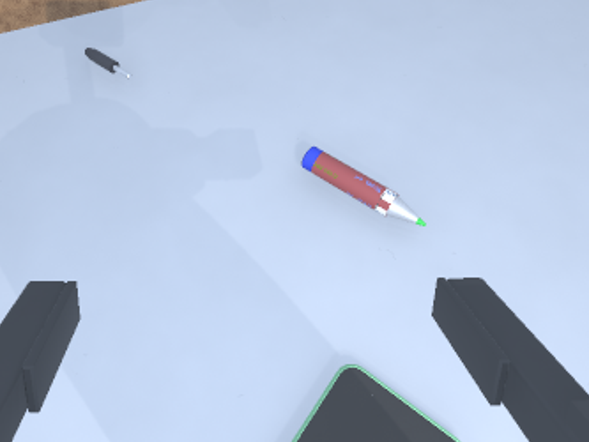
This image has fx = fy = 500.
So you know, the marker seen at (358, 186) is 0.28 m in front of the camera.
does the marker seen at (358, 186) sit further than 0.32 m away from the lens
no

